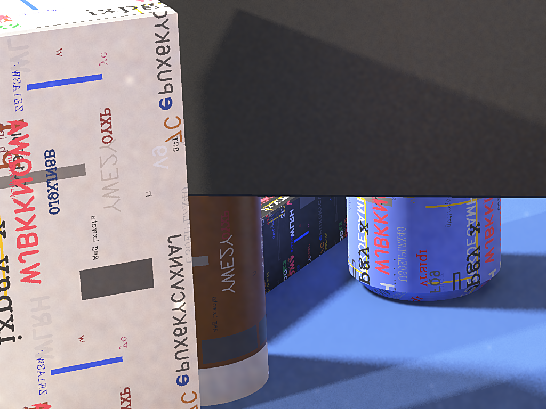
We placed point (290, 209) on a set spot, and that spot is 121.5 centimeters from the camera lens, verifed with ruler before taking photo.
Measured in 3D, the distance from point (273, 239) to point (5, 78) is 43.2 centimeters.
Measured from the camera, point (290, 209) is 121.5 centimeters away.
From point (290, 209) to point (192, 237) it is 19.1 centimeters.
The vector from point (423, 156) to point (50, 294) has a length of 20.2 centimeters.
